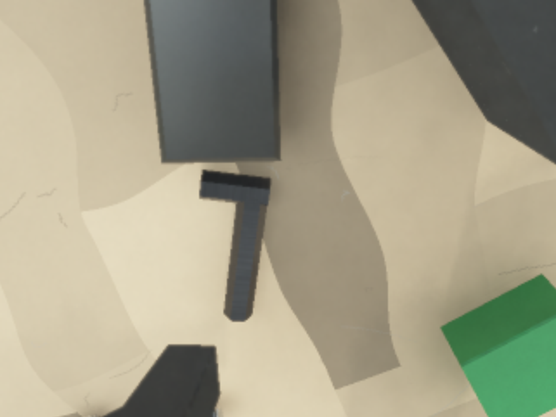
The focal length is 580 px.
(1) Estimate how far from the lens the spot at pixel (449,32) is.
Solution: Maybe 0.127 meters.
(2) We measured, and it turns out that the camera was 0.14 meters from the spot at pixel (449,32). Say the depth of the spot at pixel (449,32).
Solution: It's 0.14 meters, as stated.
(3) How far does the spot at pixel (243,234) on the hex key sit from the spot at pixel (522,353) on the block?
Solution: It comes to 0.095 meters.
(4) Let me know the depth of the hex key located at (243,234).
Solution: It's 0.173 meters away.
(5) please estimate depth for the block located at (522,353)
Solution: 0.174 meters from the camera.
